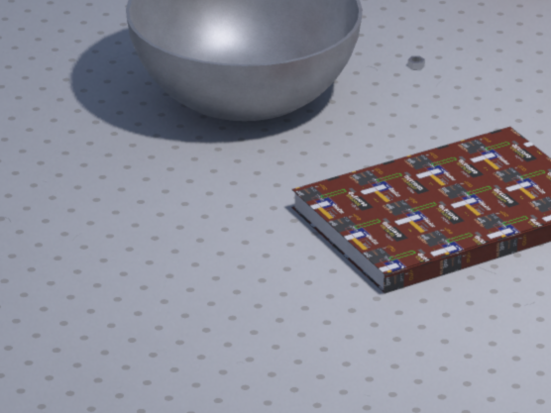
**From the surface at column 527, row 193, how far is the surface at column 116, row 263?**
around 0.32 m

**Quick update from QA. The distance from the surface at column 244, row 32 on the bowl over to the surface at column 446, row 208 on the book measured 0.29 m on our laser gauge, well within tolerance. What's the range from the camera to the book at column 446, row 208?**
around 1.89 m

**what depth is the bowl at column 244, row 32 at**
around 2.11 m

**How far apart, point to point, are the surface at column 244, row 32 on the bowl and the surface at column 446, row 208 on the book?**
0.29 m

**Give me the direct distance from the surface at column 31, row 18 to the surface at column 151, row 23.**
around 0.14 m

